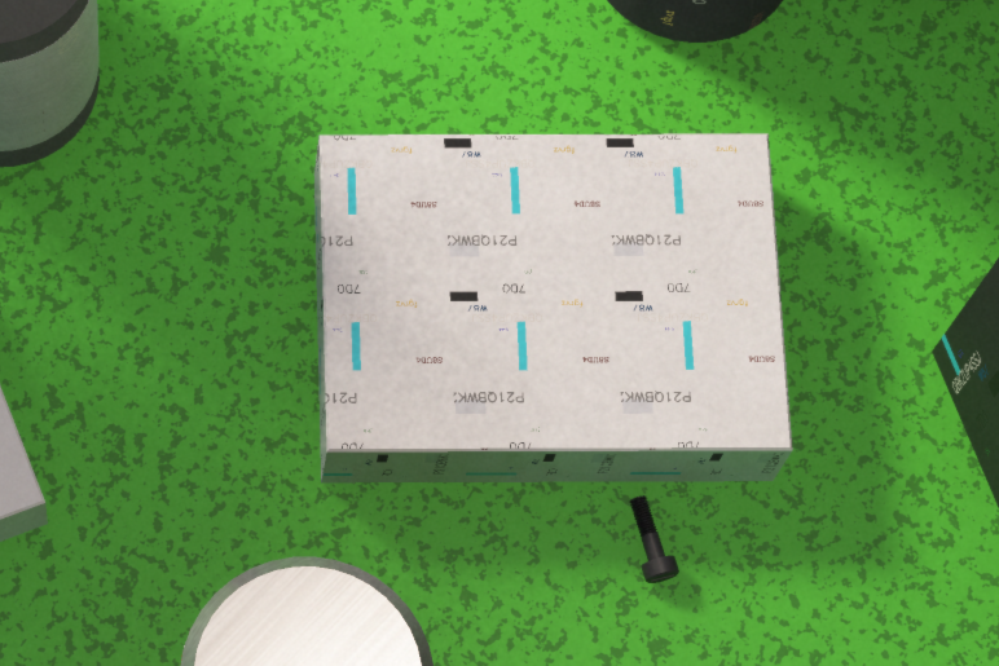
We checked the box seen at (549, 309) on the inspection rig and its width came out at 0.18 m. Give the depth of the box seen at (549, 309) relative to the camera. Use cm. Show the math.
Physical size = 18.0 cm (as stated)
Edges: (317, 308), (780, 308)
Size in pixels = 780 - 317 = 463 px
Focal length ≈ 3300 px
Distance = focal length · physical size / size in pixels = 3300 · 18.0 / 463 = 128.3 cm
